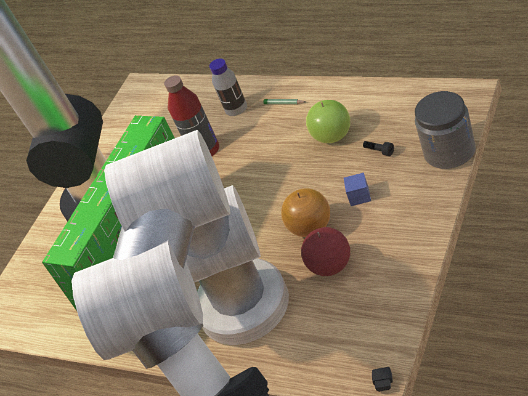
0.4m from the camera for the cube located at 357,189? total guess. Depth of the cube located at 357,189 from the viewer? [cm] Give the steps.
Physical size: about 3.6 cm
Edge pixels: (345, 192), (368, 186)
Size in the image = sqrt((368 - 345)^2 + (192 - 186)^2) = 24 px
Focal length: about 990 px
Distance = focal length * physical size / size in the image = 990 * 3.6 / 24 = 148.5 cm
